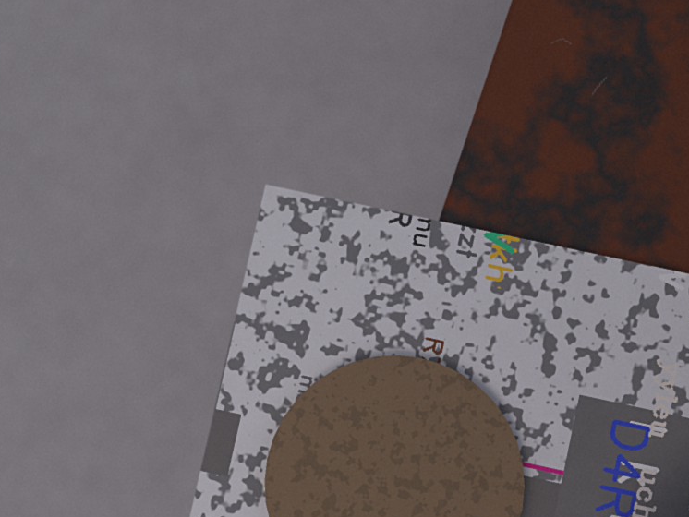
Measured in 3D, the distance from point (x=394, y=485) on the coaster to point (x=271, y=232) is 9.7 cm.
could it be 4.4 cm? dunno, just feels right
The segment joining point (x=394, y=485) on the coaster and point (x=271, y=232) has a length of 9.7 cm.
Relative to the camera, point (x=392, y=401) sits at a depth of 82.6 cm.
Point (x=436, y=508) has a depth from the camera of 81.9 cm.
